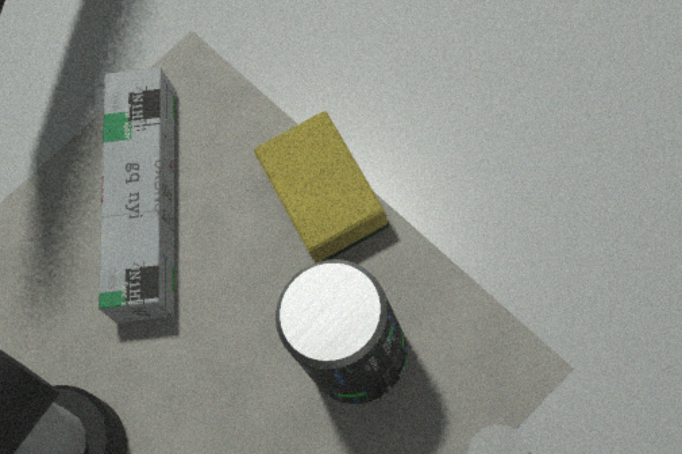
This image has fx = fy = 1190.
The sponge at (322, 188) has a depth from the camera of 88.7 cm.
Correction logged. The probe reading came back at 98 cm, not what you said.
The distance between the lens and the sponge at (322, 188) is 98 cm.
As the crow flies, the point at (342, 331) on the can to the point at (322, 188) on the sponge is 17.4 cm.
